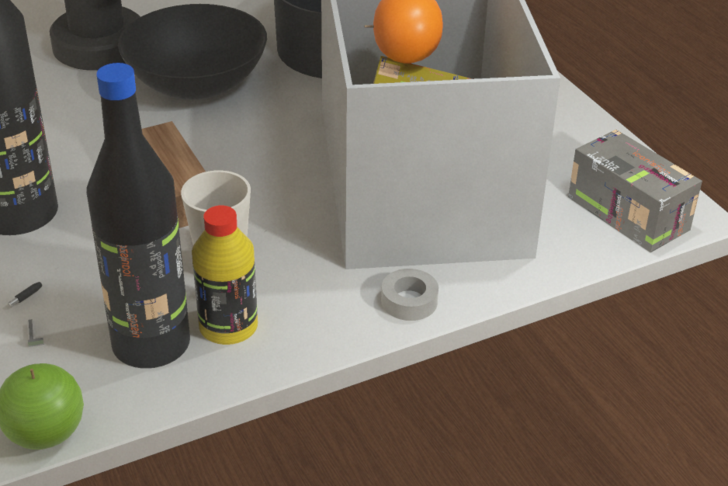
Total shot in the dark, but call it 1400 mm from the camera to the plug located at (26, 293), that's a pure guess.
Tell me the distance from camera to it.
About 1173 mm
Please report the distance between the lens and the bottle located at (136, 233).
About 1003 mm
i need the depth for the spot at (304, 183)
About 1335 mm
